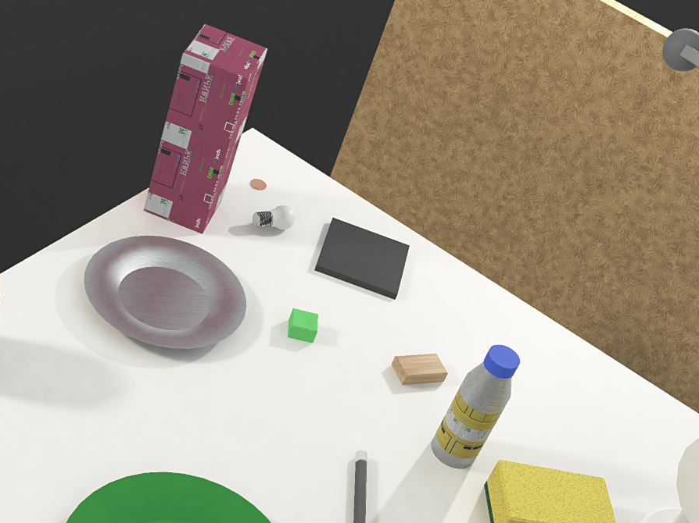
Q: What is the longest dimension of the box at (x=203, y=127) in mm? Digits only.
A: 210
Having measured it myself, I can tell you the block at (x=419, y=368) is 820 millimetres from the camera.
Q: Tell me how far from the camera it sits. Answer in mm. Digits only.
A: 820
